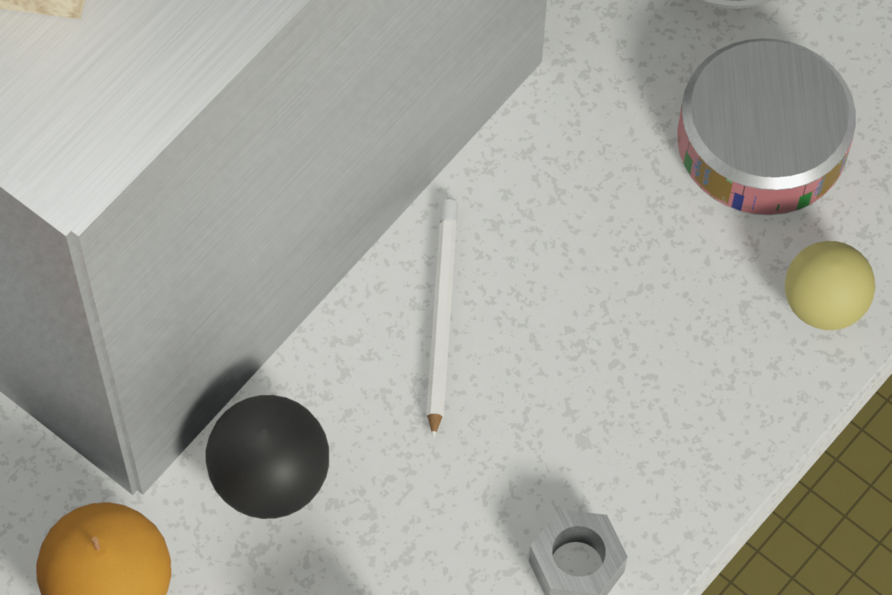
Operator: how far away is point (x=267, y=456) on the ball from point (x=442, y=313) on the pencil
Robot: ~131 millimetres.
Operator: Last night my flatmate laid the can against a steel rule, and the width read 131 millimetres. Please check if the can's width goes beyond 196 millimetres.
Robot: No.
